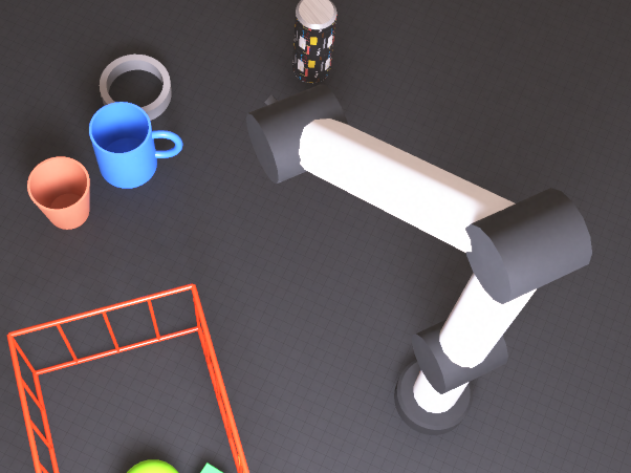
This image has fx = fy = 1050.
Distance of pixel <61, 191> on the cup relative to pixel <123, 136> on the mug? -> About 11.2 centimetres.
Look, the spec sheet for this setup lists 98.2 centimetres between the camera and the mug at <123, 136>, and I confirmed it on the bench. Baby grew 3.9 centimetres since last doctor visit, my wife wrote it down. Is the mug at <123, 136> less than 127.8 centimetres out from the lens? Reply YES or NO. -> YES.
